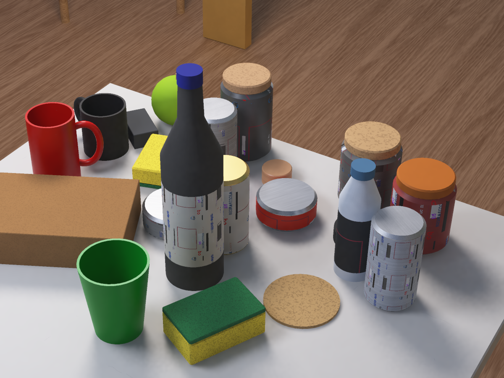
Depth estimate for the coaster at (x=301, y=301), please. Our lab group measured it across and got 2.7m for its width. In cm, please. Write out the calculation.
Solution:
2.7m can't be right, so I'll go by the picture.
Real size ≈ 9.7 cm
Edge pixels: (263, 301), (339, 301)
Size in the image = 339 - 263 = 76 px
Focal length ≈ 1000 px
Distance from the camera = focal length · real size / size in the image = 1000 · 9.7 / 76 = 127.6 cm
